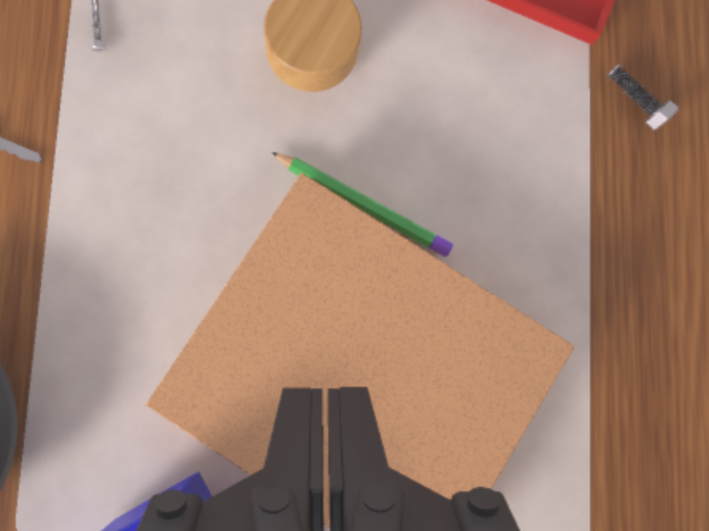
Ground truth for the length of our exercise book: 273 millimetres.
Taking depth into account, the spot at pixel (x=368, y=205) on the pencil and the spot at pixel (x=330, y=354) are 104 millimetres apart.
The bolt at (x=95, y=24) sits 439 millimetres from the camera.
